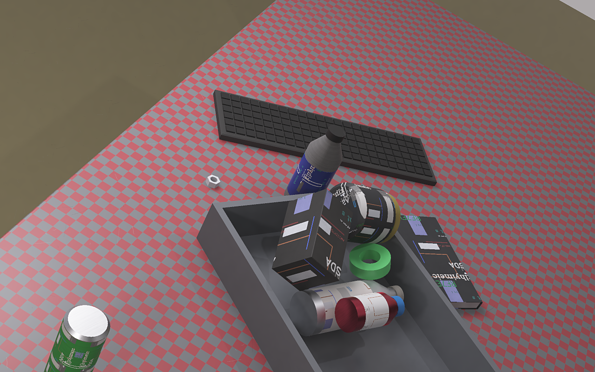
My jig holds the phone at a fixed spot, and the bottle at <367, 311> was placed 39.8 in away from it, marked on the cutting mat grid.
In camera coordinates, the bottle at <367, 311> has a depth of 39.8 in.
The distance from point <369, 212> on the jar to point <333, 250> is 3.4 in.
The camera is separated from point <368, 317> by 39.8 in.
